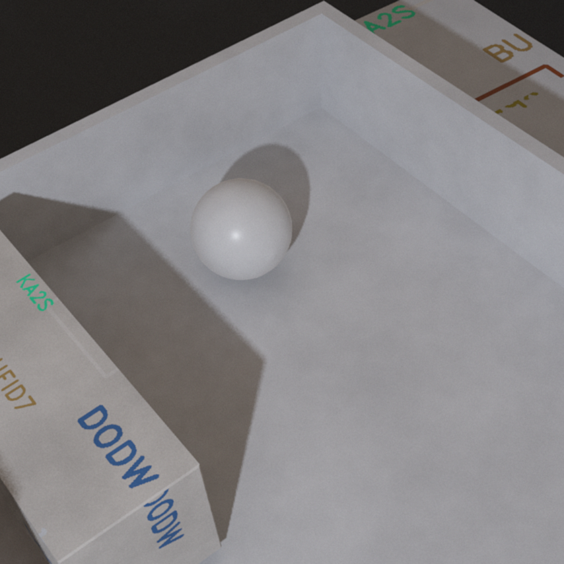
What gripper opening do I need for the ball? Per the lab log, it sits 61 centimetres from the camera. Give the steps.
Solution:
Distance = 61.0 cm (from the question)
Opposite edges: (205, 264), (277, 193)
Apparent span = √((277 - 205)² + (264 - 193)²) = 101 px
Focal length ≈ 1110 px
True span = distance × apparent span / focal length = 61.0 × 101 / 1110 = 5.6 cm
